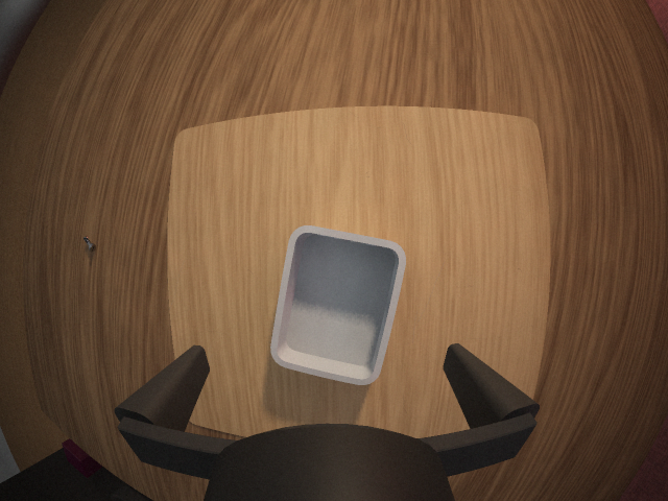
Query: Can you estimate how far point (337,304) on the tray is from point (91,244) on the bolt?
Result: 272 mm
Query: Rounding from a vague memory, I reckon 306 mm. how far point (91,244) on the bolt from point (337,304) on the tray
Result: 272 mm
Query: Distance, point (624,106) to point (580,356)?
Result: 276 mm
